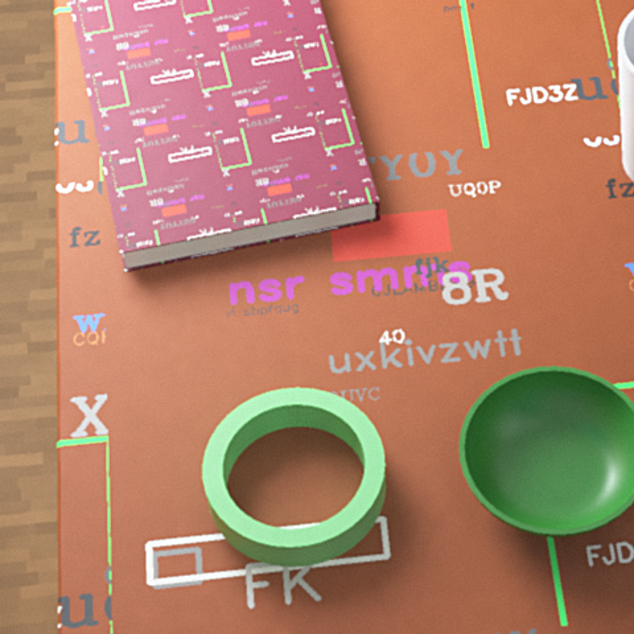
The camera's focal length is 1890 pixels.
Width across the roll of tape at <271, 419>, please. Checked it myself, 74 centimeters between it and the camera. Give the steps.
Depth = 74.0 cm (given)
Endpoints: (204, 477), (385, 477)
Span in pixels = 385 − 204 = 181 px
Actual span = depth × span in pixels ÷ focal length = 74.0 × 181 ÷ 1890 = 7.1 cm
